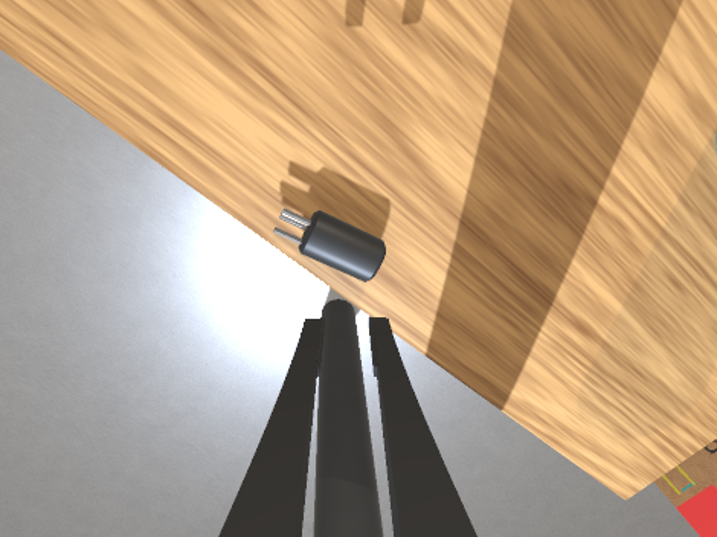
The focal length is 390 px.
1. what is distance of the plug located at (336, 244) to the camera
226 mm.
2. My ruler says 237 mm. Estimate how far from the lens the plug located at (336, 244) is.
237 mm.
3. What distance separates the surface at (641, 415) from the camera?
349 mm.
